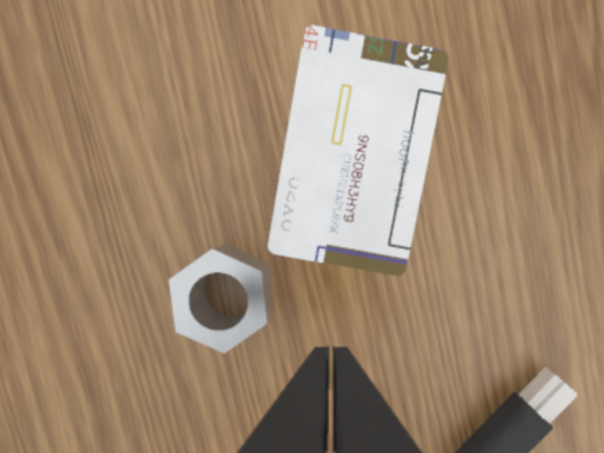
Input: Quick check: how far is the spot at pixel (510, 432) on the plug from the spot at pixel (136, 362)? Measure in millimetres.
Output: about 146 mm
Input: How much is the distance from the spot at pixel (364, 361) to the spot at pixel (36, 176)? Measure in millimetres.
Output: about 145 mm
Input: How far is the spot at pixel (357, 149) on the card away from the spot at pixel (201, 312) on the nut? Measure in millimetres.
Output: about 84 mm
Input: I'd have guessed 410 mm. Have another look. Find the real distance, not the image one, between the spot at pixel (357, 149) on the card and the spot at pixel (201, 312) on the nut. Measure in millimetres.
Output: about 84 mm
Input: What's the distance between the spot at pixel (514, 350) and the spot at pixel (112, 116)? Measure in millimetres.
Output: about 180 mm
